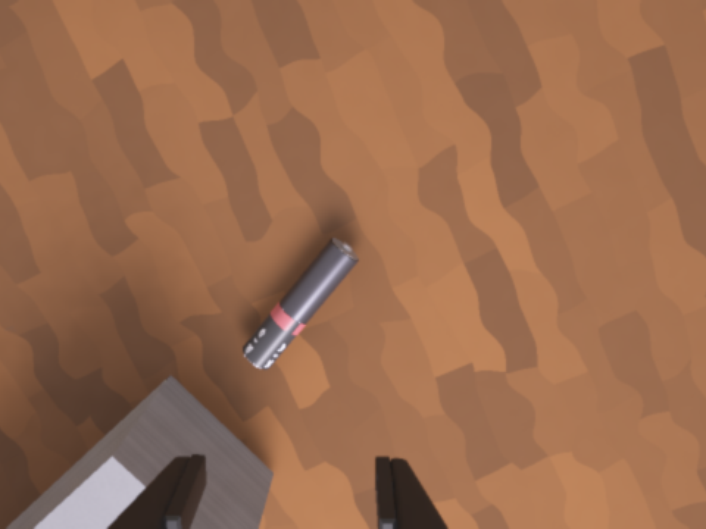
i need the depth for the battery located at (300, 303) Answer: The battery located at (300, 303) sits about 0.202 m away.
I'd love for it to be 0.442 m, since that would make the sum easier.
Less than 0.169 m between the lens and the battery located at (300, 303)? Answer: no
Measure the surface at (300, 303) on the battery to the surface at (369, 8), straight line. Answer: About 0.084 m apart.
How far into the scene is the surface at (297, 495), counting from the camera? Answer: Somewhere near 0.23 m.
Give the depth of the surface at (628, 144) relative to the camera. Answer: Depth: 0.197 m.
